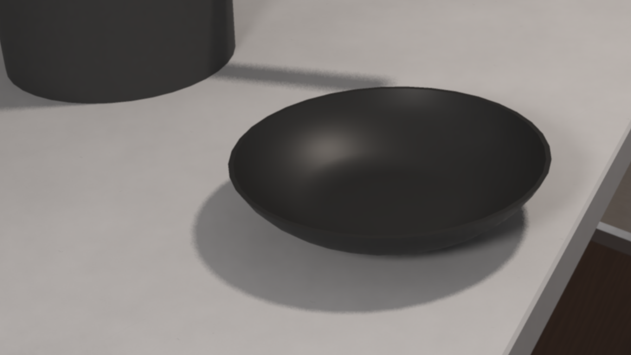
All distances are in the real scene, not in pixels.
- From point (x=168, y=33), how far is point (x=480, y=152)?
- approx. 23.7 centimetres
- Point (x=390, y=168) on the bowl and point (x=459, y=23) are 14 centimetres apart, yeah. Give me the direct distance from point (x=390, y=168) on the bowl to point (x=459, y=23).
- 14 centimetres
